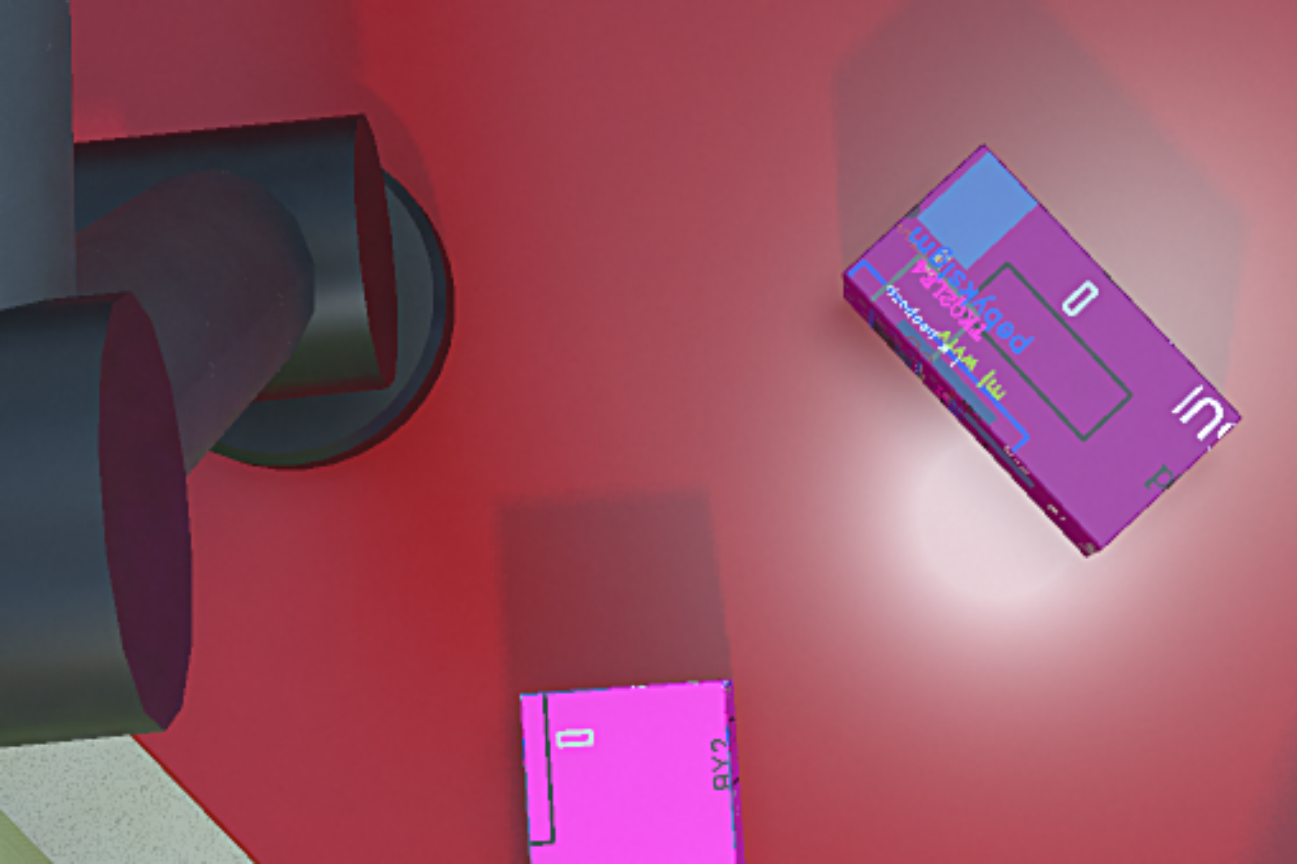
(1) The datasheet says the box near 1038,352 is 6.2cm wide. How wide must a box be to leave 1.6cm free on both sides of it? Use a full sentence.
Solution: It works out to 9.4cm.
